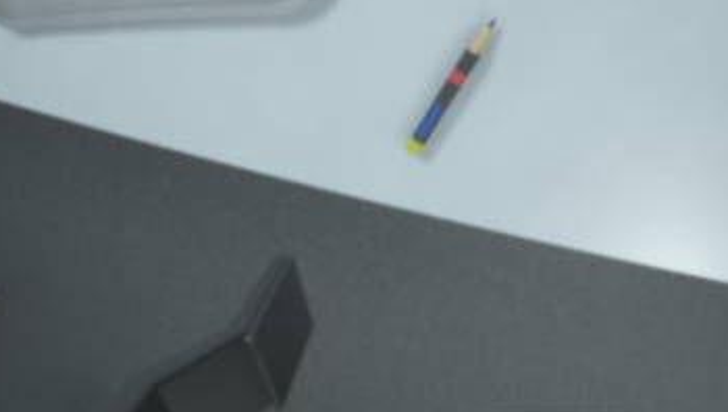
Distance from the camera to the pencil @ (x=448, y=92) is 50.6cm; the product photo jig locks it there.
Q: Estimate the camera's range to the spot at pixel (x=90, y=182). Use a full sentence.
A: The spot at pixel (x=90, y=182) has a depth from the camera of 222.8cm.
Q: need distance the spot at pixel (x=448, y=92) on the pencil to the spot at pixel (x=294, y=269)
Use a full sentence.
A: The distance from the spot at pixel (x=448, y=92) on the pencil to the spot at pixel (x=294, y=269) is 35cm.
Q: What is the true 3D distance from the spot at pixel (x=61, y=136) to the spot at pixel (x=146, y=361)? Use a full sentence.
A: A straight line from the spot at pixel (x=61, y=136) to the spot at pixel (x=146, y=361) would be 113.6cm long.
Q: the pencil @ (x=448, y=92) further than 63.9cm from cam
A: No.
